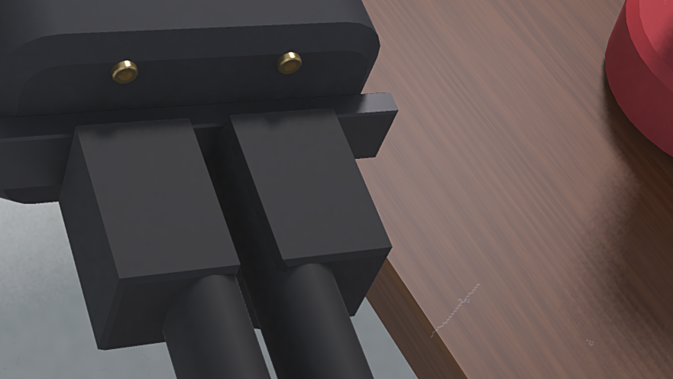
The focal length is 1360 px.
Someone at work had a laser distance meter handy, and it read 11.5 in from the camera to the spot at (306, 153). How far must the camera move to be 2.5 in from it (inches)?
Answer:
9 in
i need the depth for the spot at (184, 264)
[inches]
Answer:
10.4 in
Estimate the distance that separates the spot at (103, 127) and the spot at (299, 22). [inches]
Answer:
1.9 in
